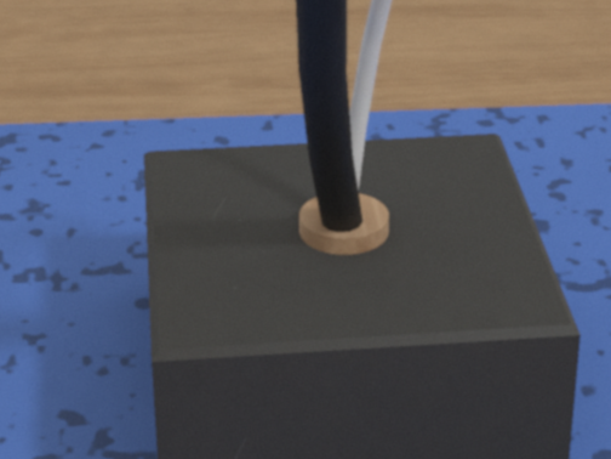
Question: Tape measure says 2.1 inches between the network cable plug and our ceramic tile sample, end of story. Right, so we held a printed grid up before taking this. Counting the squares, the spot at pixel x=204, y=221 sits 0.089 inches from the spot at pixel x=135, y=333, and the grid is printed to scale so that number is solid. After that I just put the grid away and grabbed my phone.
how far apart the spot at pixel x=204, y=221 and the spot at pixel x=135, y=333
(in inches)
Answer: 0.089 inches can't be right. It looks like about 2.2 inches.

